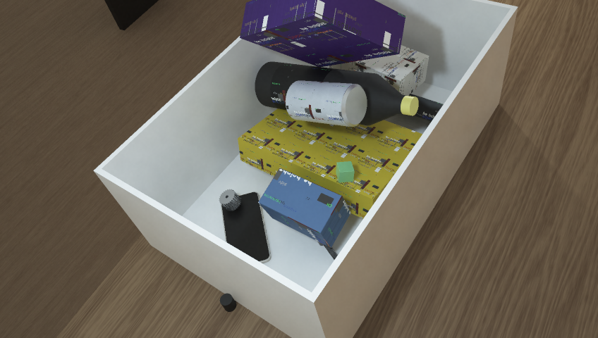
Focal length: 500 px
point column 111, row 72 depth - 274.9 centimetres
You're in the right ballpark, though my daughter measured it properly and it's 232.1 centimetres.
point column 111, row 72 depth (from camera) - 232.1 centimetres
